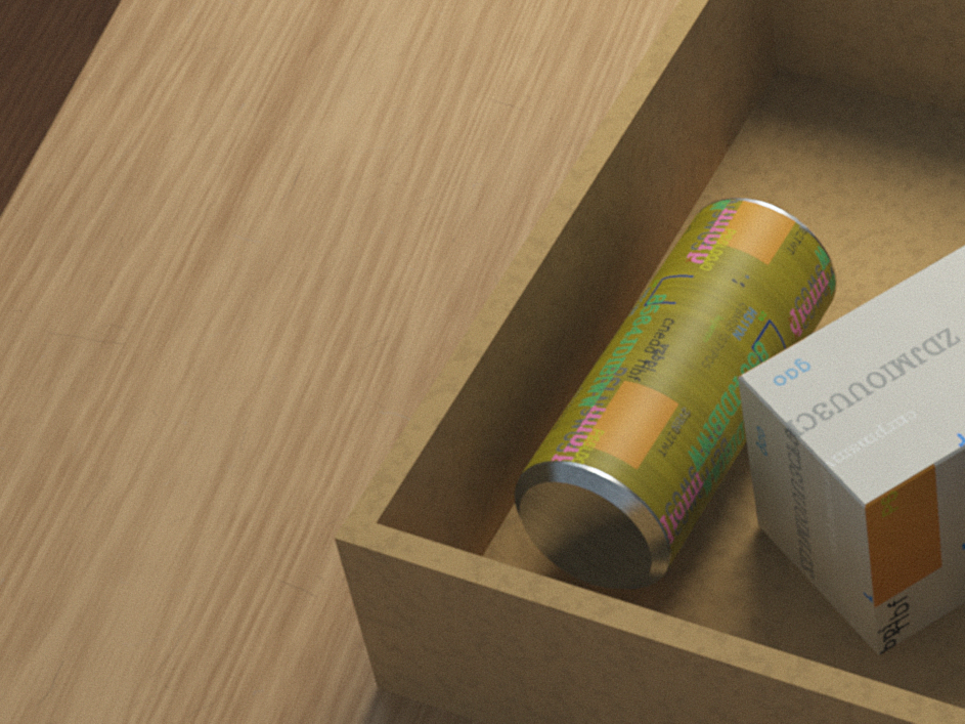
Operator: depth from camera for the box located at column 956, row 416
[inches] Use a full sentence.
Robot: The distance between the lens and the box located at column 956, row 416 is 37.2 inches.
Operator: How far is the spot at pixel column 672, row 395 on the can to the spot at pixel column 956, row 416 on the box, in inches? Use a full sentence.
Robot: The direct distance between the spot at pixel column 672, row 395 on the can and the spot at pixel column 956, row 416 on the box works out to 3.6 inches.
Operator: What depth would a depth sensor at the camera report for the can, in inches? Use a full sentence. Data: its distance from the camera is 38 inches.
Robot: The can is at a depth of 38 inches.
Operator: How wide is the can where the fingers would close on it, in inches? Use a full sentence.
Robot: The width of the can is 2 inches.
